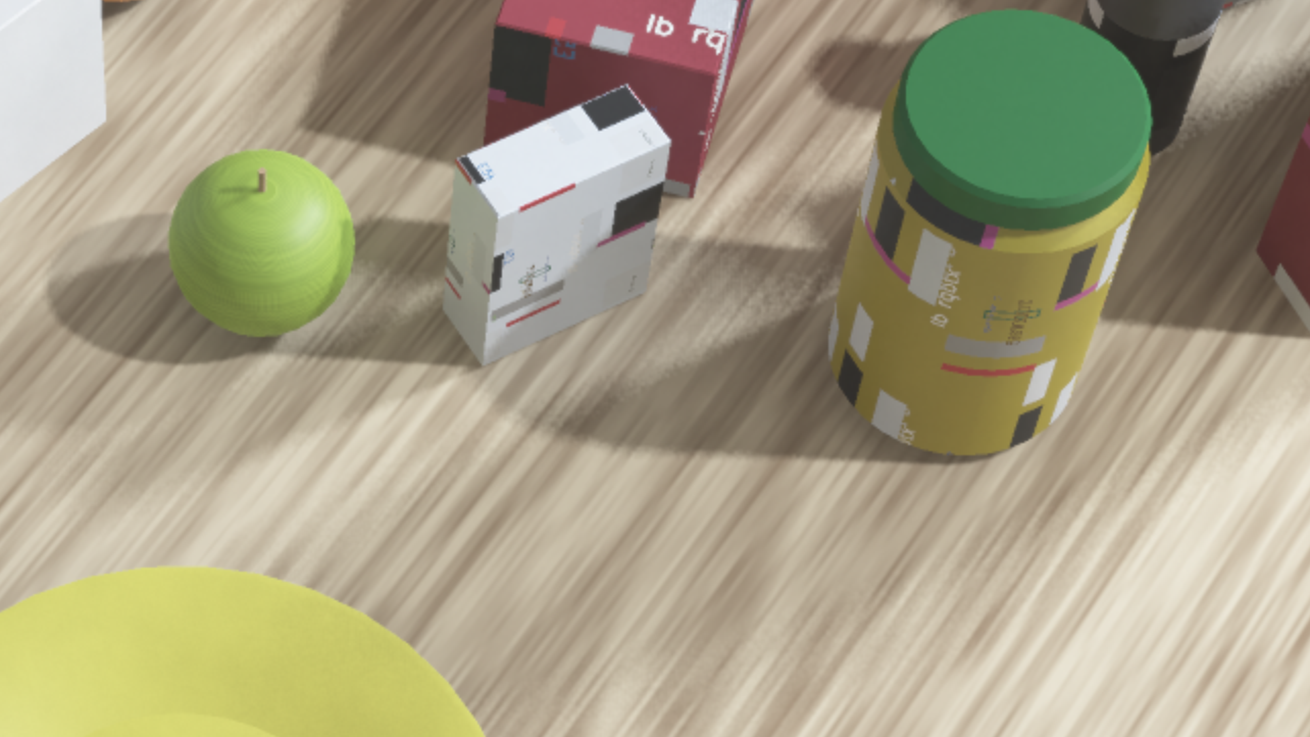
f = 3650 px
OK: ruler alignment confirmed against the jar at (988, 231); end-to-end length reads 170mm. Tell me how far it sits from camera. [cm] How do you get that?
True size ≈ 17.0 cm (your figure)
Edge pixels: (937, 452), (1046, 14)
Size in pixels = √((1046 − 937)² + (452 − 14)²) = 451 px
Depth = focal length × true size ÷ size in pixels = 3650 × 17.0 ÷ 451 = 137.6 cm
